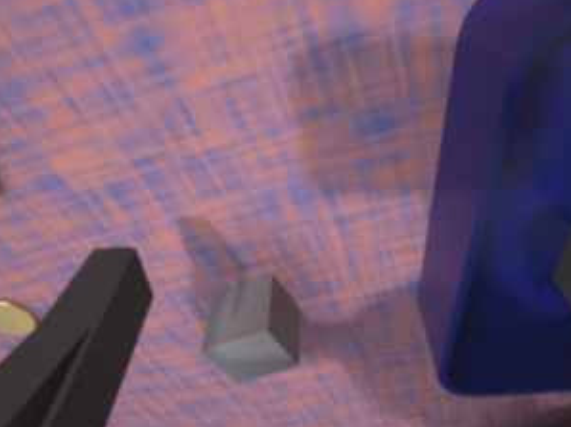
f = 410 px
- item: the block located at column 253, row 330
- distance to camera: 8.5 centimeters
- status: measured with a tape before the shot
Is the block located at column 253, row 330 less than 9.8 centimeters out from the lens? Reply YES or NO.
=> YES
